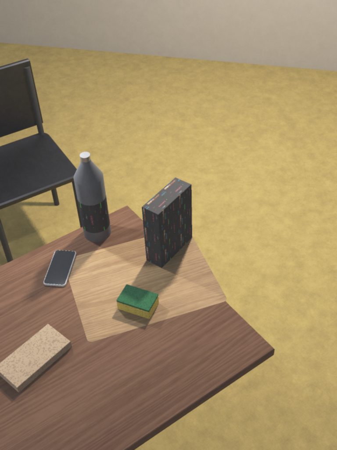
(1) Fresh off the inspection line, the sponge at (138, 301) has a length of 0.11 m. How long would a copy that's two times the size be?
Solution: 0.22 m
